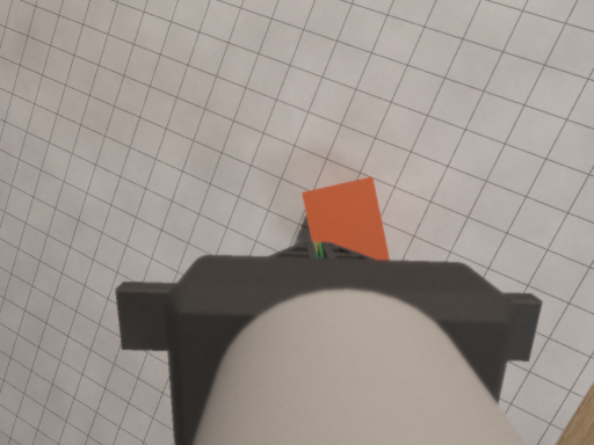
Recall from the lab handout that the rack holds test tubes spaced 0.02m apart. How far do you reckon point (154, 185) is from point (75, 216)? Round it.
approx. 0.08m
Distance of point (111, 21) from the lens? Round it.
approx. 0.28m
